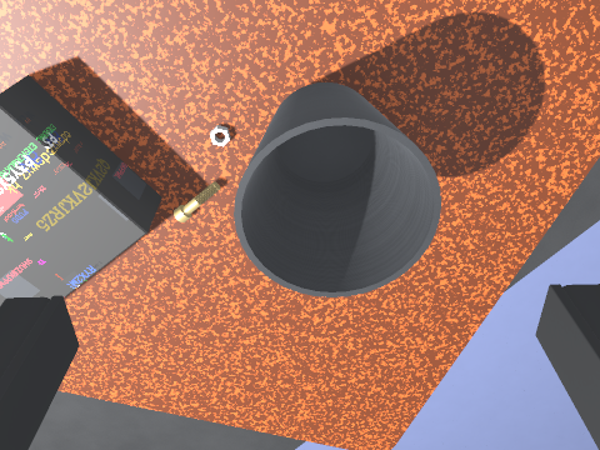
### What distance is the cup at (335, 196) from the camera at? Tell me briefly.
The depth is 293 millimetres.

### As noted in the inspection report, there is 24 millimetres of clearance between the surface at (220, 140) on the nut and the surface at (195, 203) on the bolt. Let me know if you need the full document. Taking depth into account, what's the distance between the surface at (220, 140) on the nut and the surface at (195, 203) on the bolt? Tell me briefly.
It comes to 24 millimetres.

